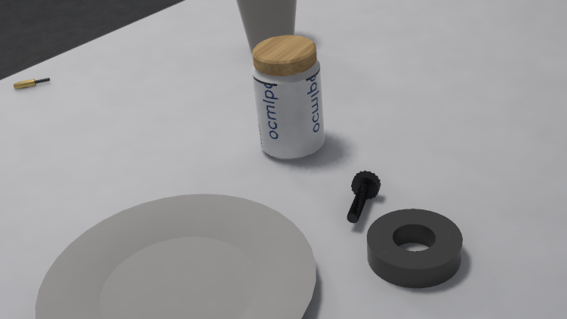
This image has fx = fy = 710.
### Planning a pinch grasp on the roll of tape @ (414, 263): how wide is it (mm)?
68 mm

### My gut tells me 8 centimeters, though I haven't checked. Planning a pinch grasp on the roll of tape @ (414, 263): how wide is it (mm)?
68 mm

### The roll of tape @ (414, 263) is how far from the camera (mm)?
514 mm

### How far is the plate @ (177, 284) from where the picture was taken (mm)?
547 mm

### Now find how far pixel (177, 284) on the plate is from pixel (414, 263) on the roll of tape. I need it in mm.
179 mm

